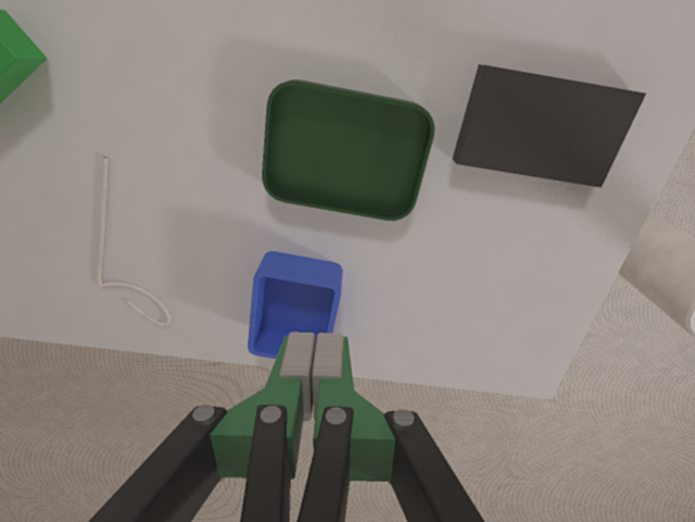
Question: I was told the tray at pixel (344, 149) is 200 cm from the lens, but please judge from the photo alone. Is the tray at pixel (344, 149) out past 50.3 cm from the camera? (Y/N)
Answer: N

